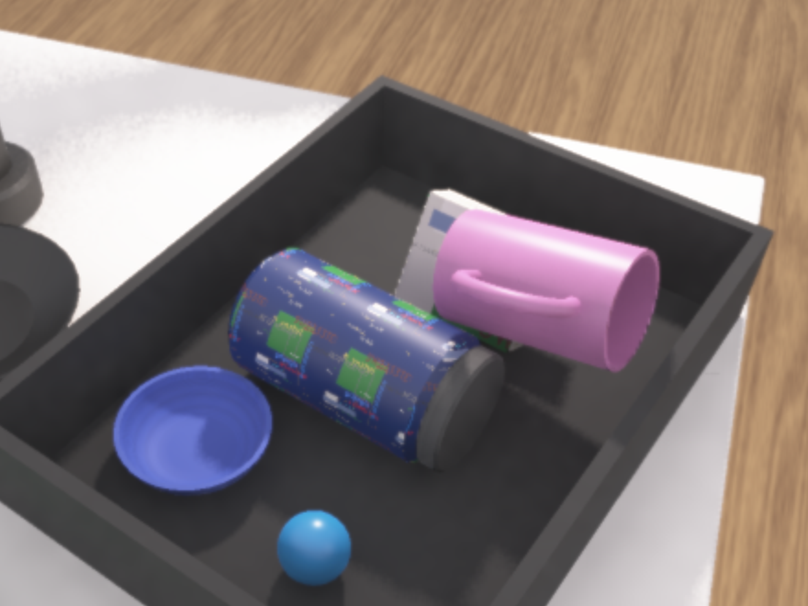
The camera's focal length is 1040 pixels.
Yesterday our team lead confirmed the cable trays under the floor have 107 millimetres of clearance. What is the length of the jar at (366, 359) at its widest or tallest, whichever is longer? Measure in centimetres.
around 16.5 cm
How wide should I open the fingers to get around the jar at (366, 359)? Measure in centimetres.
around 7.9 cm
